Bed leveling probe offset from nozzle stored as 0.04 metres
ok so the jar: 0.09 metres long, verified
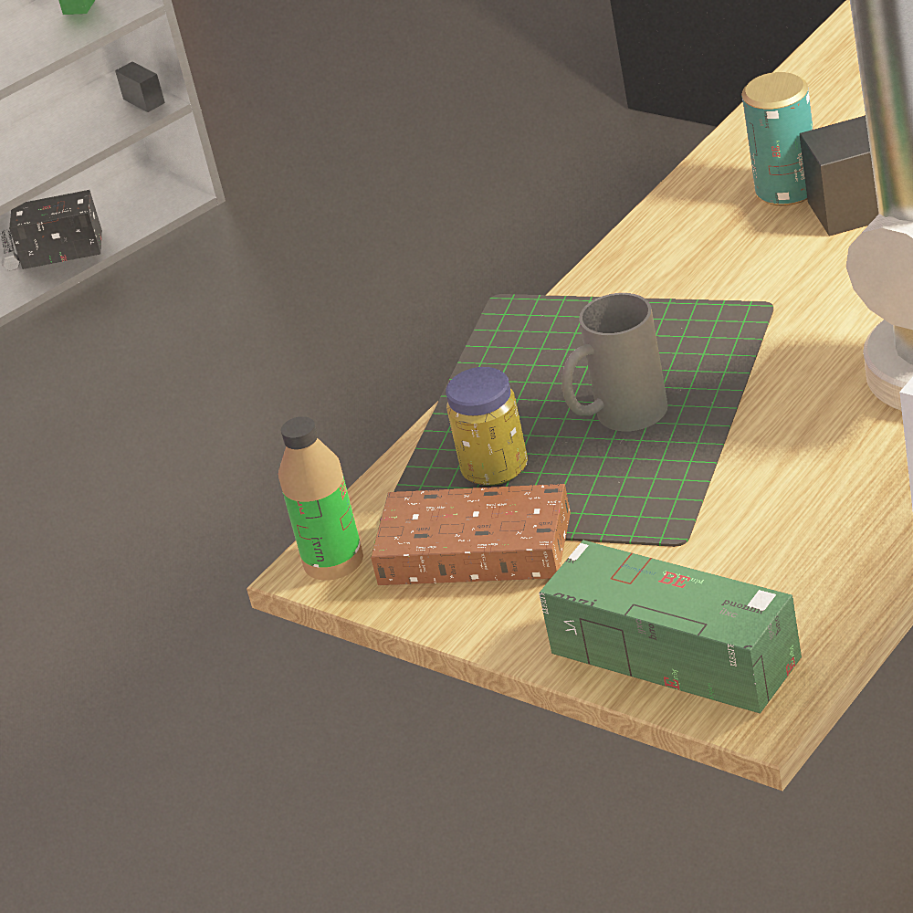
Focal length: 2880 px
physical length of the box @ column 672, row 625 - 0.18 metres.
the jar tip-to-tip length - 0.09 metres.
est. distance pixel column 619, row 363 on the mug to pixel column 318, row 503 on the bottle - 0.26 metres.
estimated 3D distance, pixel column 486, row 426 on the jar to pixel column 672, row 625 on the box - 0.28 metres.
